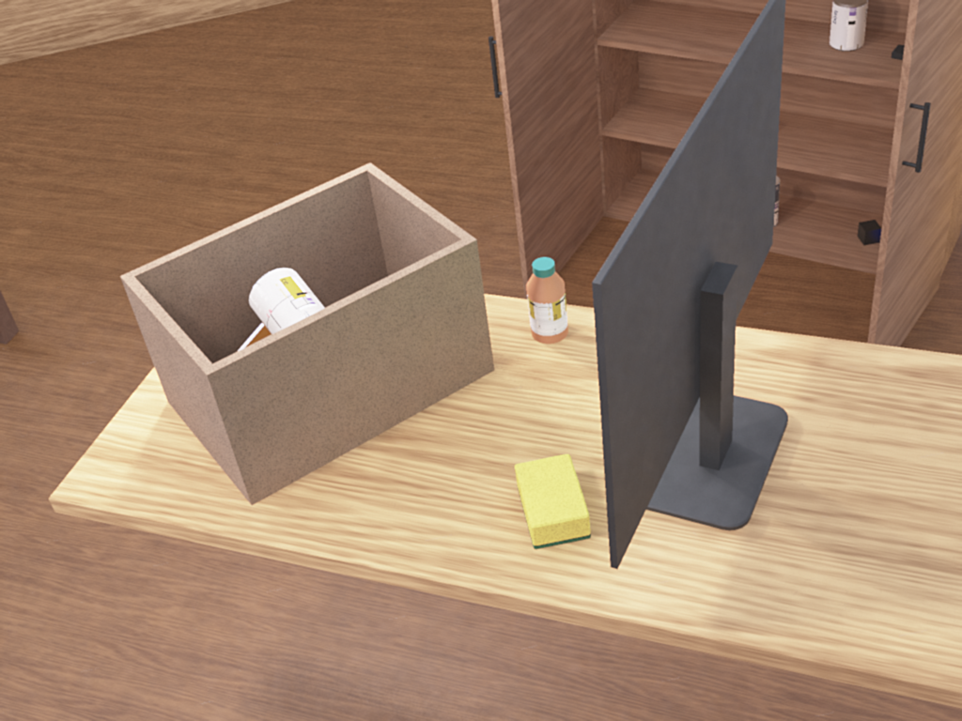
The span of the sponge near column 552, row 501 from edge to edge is 0.07 m.
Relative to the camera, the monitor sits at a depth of 1.3 m.
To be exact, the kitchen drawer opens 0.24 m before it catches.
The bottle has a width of 0.05 m.
